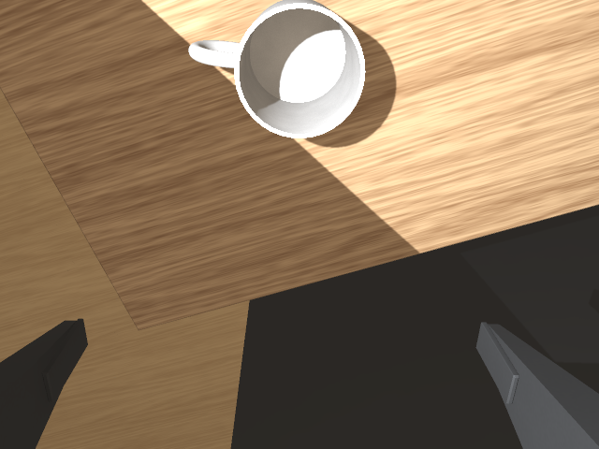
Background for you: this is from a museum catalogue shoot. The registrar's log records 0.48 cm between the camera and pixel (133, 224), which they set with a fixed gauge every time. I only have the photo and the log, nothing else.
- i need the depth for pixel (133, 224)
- It looks closer to 0.48 m, so I'd double-check that 0.48 cm.
